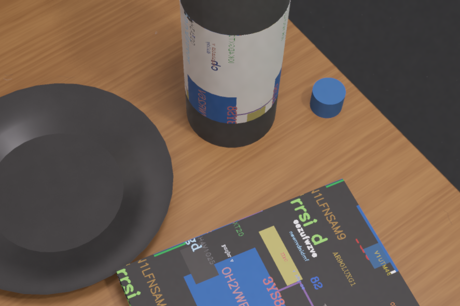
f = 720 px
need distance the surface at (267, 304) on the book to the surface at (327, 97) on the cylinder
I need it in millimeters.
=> I'd say 224mm.
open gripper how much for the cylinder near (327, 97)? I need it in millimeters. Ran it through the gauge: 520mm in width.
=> I think there's been a mix-up: it looks like 31mm, not 520mm.
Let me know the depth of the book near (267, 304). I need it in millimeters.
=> The depth is 589mm.
